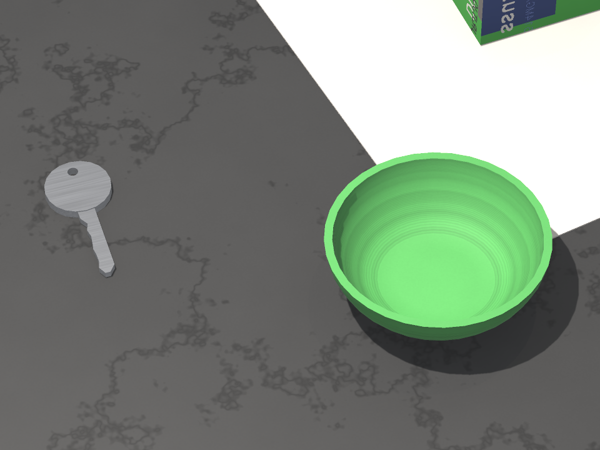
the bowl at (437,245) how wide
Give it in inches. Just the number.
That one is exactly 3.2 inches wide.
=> 3.2
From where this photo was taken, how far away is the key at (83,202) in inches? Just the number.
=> 38.7
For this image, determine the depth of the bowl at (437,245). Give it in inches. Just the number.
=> 38.3
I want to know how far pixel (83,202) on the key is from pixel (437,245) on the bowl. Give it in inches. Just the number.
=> 5.3
